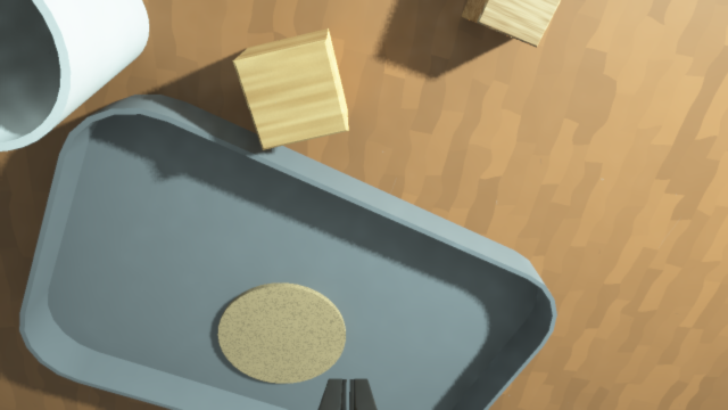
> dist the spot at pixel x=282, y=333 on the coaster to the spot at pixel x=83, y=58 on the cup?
21.3 cm.
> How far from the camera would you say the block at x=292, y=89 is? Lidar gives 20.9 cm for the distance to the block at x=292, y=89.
20.9 cm.
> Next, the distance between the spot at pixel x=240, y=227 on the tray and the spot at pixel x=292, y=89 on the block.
10.8 cm.
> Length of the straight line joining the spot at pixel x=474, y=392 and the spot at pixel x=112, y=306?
26.1 cm.
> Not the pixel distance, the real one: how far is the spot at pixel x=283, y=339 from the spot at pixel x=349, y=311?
5 cm.
